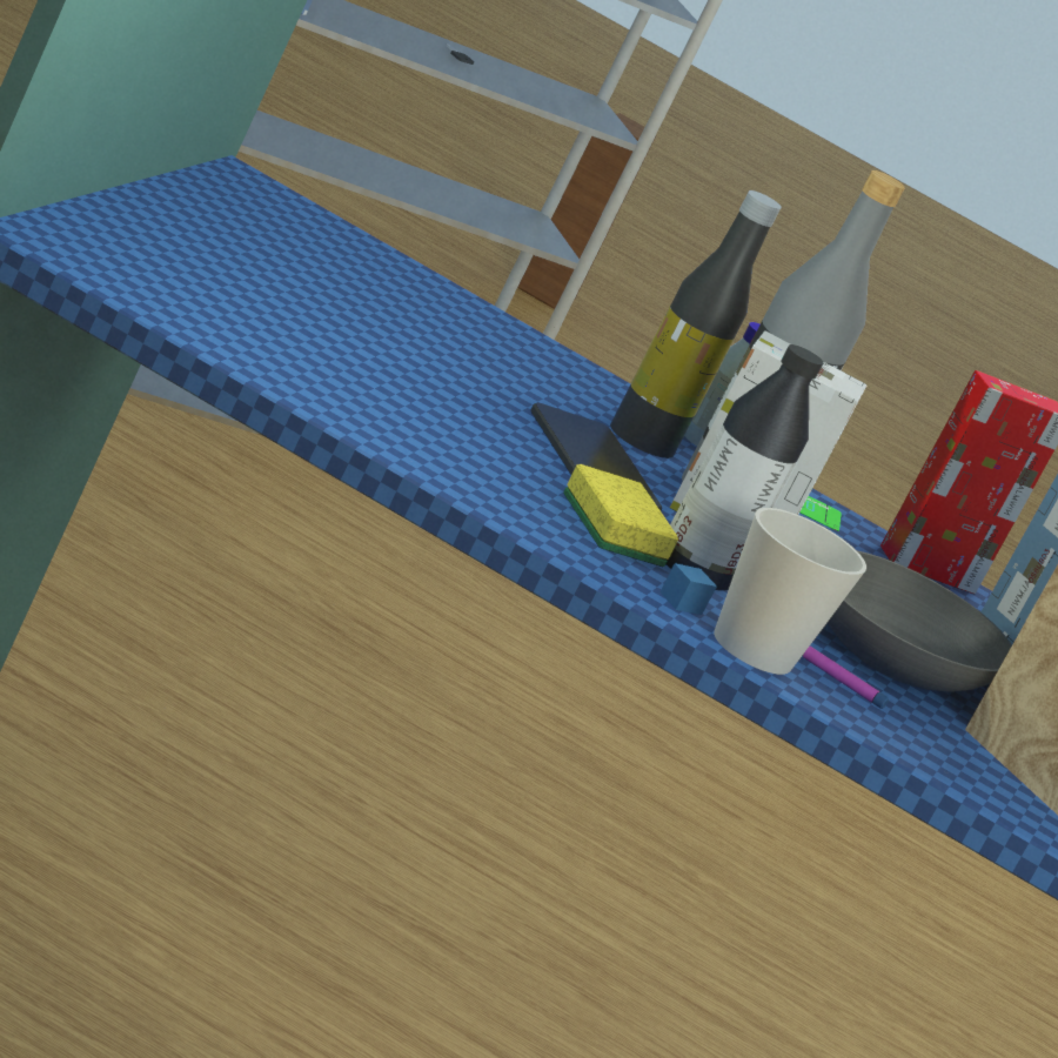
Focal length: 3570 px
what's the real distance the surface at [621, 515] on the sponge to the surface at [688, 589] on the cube 0.09 m or so.
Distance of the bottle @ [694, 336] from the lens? The depth is 2.94 m.
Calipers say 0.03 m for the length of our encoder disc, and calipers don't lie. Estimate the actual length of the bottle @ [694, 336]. Roughly 0.24 m at its longest.
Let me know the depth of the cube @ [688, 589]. The depth is 2.66 m.
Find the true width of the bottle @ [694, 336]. It's about 0.06 m across.
